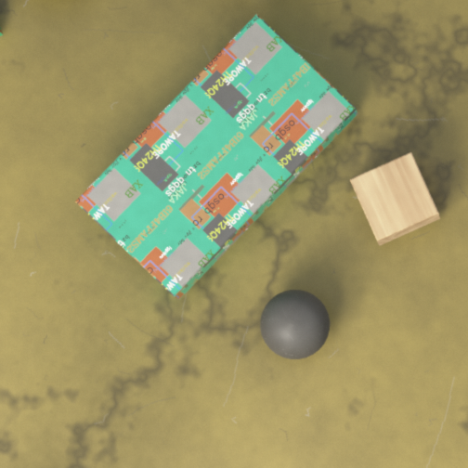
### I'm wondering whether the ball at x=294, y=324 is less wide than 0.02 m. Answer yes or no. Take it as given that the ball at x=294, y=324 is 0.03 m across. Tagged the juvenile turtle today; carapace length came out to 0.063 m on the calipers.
No

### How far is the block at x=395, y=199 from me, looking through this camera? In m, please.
The camera is 1.49 m from the block at x=395, y=199.

